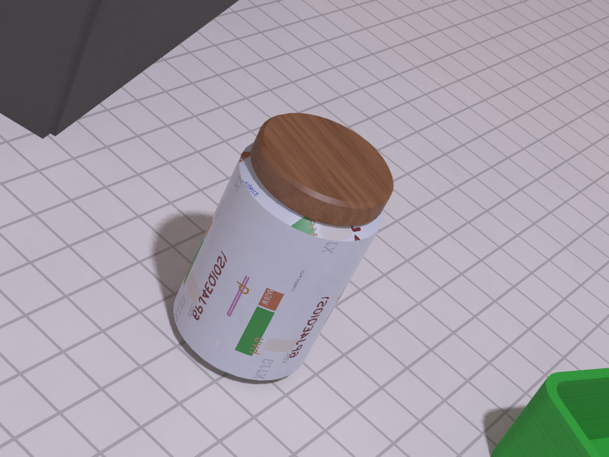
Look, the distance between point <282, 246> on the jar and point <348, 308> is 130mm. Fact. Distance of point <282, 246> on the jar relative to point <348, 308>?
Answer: 130mm
